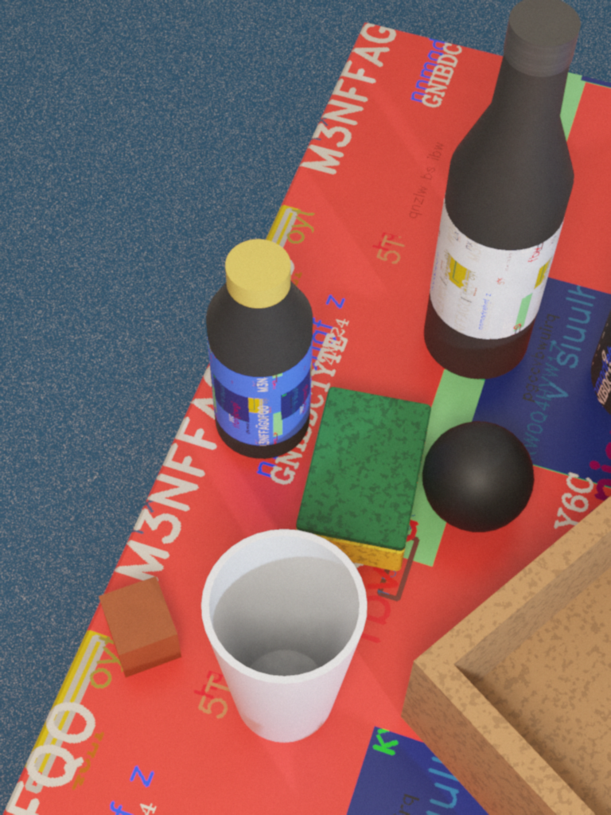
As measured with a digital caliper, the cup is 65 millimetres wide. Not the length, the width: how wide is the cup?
The answer is 65 millimetres.
